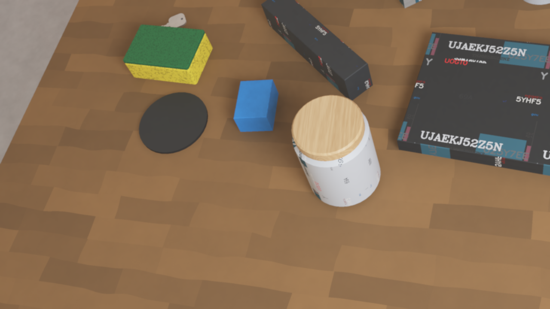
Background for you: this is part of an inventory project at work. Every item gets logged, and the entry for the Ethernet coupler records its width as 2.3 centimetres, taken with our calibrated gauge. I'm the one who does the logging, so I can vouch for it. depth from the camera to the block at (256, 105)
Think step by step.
Actual size ≈ 5.2 cm
Edge pixels: (236, 102), (275, 108)
Size in pixels = √((275 − 236)² + (108 − 102)²) = 39 px
Focal length ≈ 740 px
Depth = focal length × actual size / size in pixels = 740 × 5.2 / 39 = 98.7 cm
